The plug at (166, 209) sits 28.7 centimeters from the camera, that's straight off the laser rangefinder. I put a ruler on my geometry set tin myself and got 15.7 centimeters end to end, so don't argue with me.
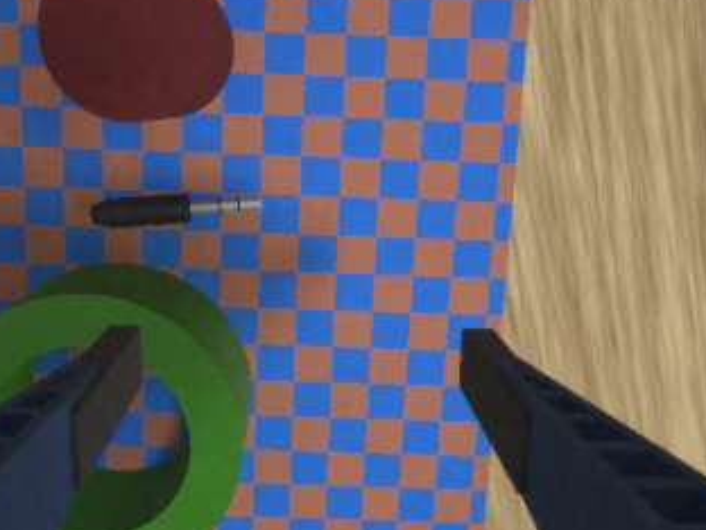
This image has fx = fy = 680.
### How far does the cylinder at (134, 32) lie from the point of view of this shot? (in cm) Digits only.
22

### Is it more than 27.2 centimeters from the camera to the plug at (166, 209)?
Yes.

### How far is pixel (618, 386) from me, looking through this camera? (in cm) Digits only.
33.8

